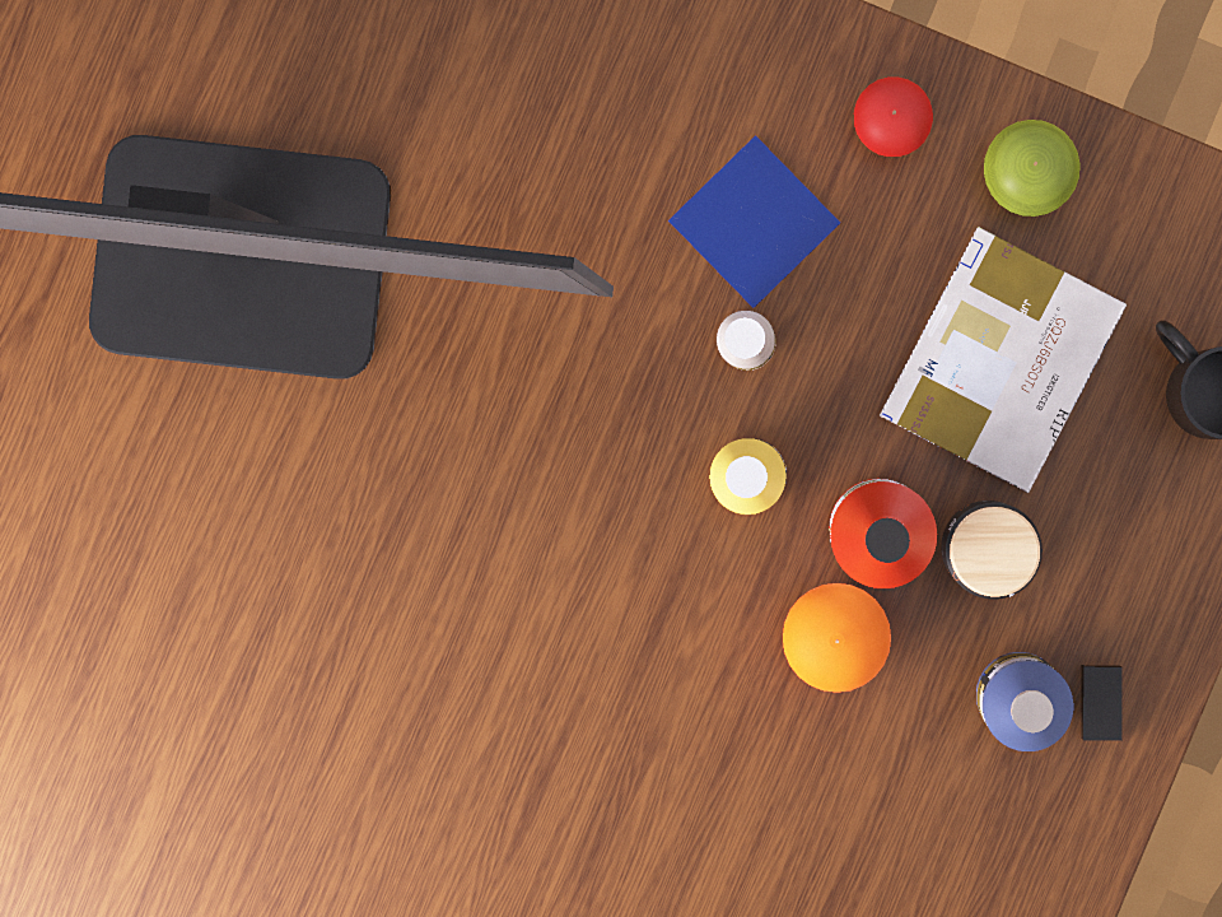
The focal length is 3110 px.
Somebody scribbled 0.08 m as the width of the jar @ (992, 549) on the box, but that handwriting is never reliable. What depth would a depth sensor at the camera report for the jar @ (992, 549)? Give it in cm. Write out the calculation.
True span ≈ 7.5 cm
Edges: (946, 527), (1037, 572)
Span in the image = √((1037 - 946)² + (572 - 527)²) = 102 px
Depth = focal length × true span / span in the image = 3110 × 7.5 / 102 = 228.7 cm
